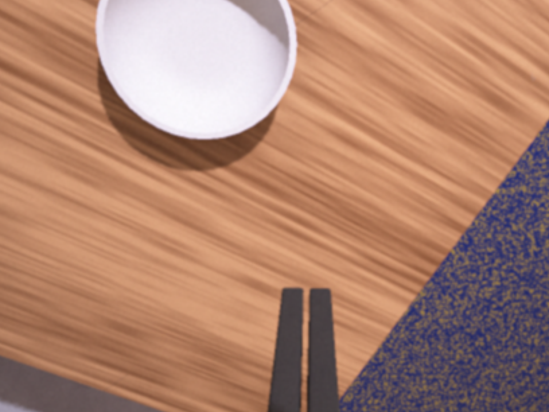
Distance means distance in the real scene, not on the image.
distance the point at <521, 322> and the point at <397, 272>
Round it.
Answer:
130 cm
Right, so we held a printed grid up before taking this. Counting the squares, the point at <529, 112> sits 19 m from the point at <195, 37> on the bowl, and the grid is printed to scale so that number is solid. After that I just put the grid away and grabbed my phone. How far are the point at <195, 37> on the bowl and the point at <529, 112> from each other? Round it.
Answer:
It looks closer to 19 cm, so I'd double-check that 19 m.
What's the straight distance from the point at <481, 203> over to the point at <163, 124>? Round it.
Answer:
19 cm
